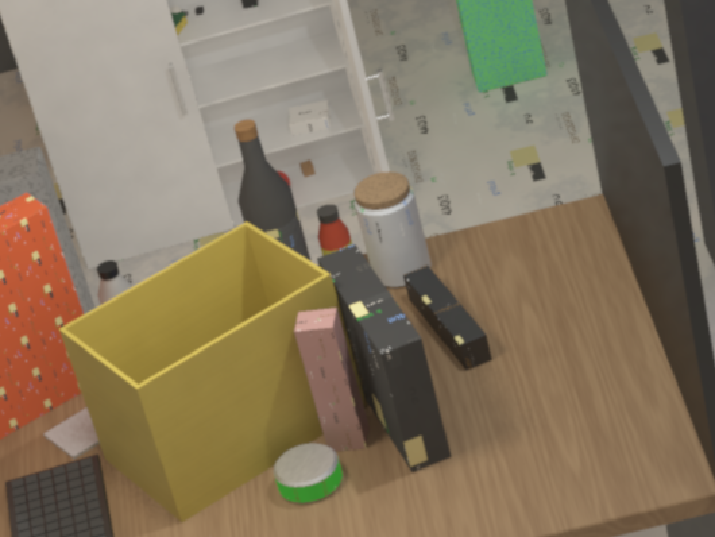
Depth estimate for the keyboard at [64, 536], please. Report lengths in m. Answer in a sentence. The z-distance from the camera to the keyboard at [64, 536] is 3.12 m.
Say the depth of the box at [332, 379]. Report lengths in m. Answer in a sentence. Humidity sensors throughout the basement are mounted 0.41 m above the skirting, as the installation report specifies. The z-distance from the camera to the box at [332, 379] is 3.1 m.
